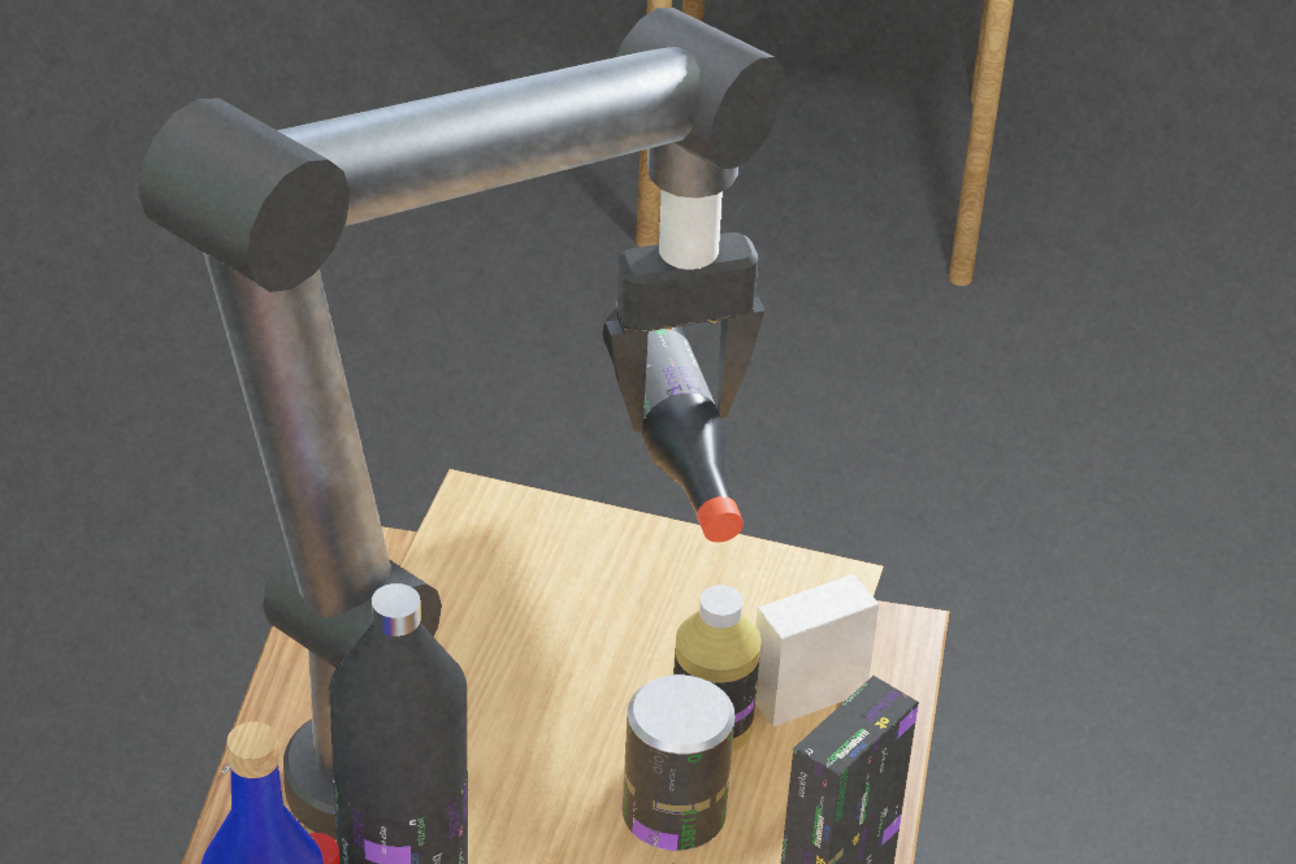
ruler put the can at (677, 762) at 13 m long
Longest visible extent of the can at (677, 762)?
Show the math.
13 m can't be right, so I'll go by the picture.
Distance ≈ 203.8 cm
Edge pixels: (673, 850), (682, 676)
Size in the image = √((682 − 673)² + (850 − 676)²) = 174 px
Focal length ≈ 2920 px
Real size = distance × size in the image ÷ focal length = 203.8 × 174 ÷ 2920 = 12.1 cm
